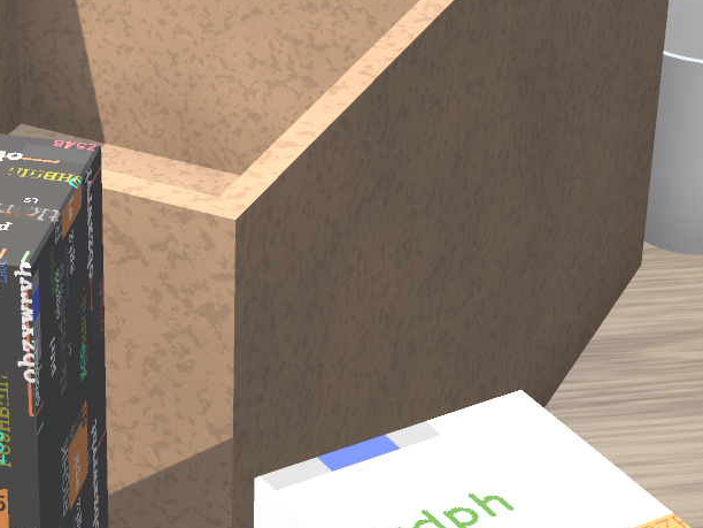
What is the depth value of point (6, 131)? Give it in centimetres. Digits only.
115
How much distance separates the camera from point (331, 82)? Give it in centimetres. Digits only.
108
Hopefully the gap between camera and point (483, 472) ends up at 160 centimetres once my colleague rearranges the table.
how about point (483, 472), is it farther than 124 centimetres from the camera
Nope
